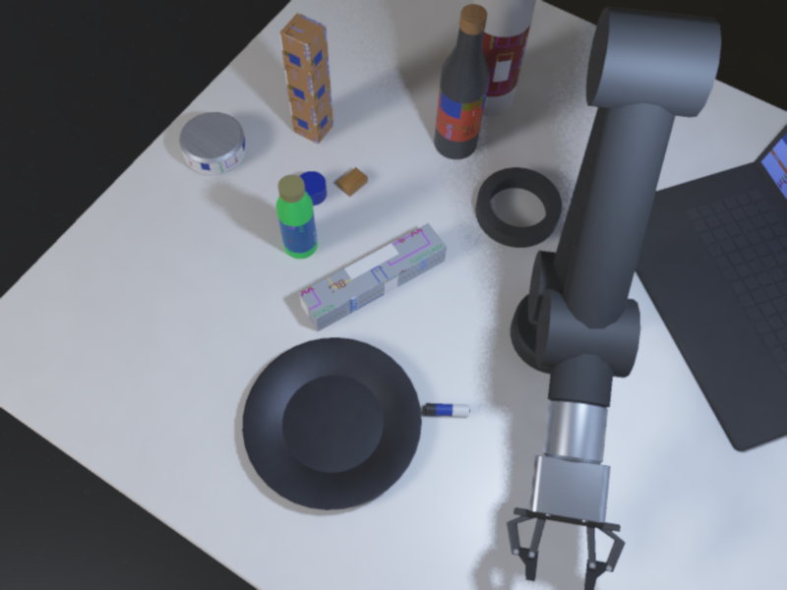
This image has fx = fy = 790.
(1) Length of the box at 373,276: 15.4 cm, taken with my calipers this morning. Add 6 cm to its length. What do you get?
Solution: 21.4 cm.
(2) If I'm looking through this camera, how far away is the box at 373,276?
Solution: 77.4 cm.
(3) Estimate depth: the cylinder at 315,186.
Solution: 83.3 cm.
